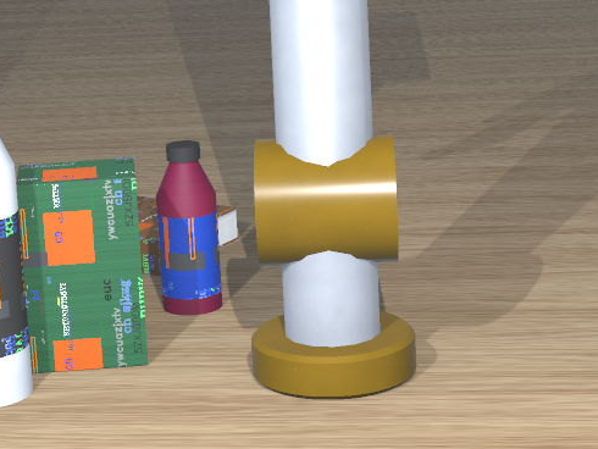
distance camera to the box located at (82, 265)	1.57m
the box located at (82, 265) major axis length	0.17m
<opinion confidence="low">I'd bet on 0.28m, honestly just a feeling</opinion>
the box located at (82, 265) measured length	0.17m
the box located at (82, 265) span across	0.1m
